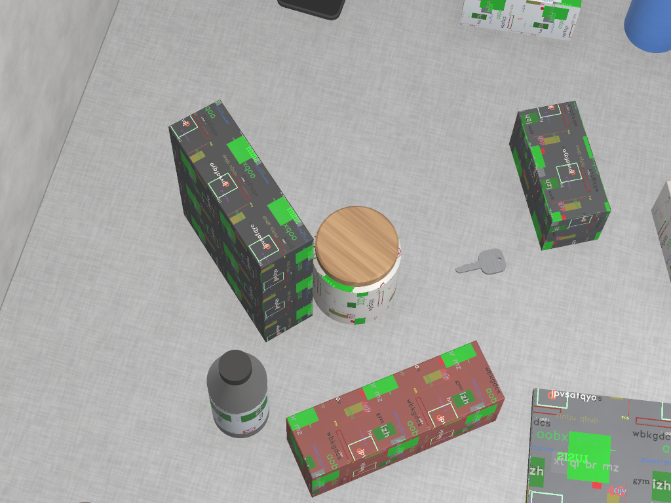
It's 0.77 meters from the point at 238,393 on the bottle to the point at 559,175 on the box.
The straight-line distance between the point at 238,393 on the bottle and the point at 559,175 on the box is 0.77 meters.
